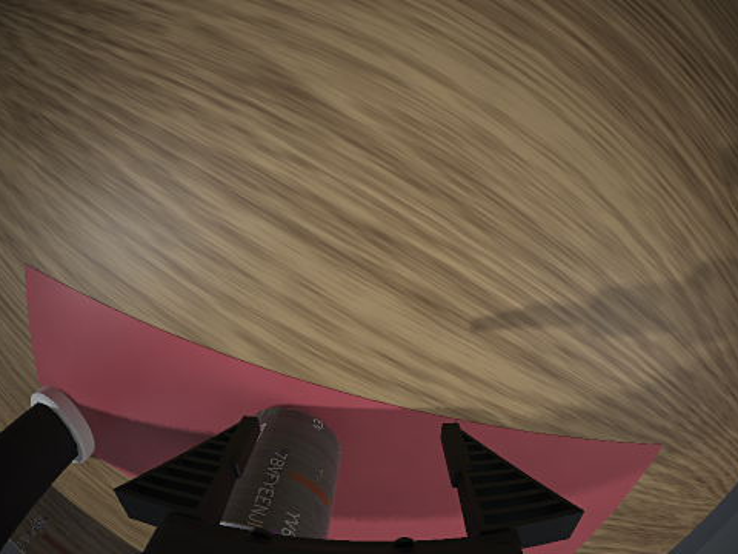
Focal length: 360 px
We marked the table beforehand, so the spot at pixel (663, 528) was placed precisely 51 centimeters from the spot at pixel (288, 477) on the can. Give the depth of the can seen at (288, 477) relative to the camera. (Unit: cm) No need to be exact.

17 centimeters

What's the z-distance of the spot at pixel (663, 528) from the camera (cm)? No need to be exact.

27 centimeters

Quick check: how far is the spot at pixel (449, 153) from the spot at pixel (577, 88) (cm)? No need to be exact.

9 centimeters

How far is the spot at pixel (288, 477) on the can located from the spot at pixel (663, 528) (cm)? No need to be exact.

51 centimeters

